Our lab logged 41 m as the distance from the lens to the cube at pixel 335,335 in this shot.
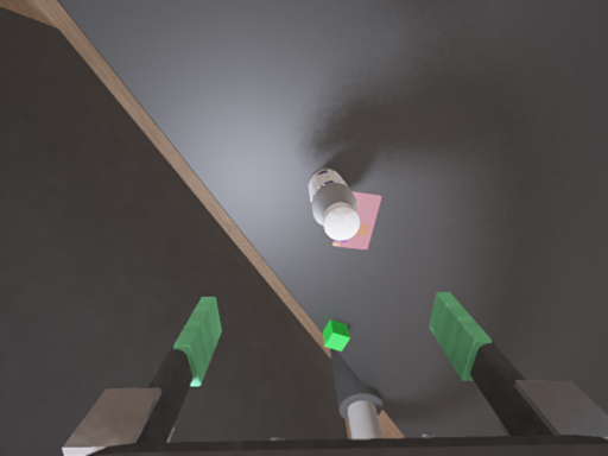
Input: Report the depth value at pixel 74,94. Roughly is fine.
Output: 73 centimeters.
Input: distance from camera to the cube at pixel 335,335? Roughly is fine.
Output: 41 m can't be right. It looks like about 41 centimeters.
